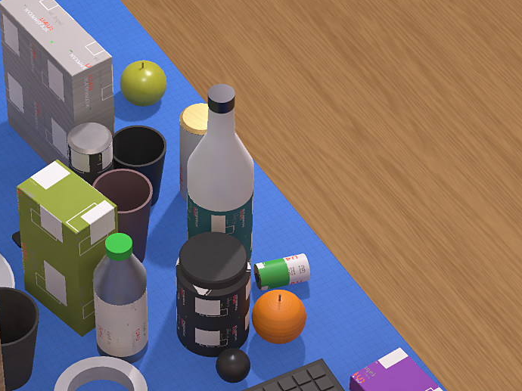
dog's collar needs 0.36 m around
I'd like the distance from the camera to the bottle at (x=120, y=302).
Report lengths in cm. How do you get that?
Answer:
Actual size ~ 5.8 cm
Edges: (94, 299), (146, 297)
Size in the image = sqrt((146 - 94)**2 + (299 - 297)**2) = 52 px
Focal length ~ 2250 px
Distance = focal length * actual size / size in the image = 2250 * 5.8 / 52 = 251.0 cm
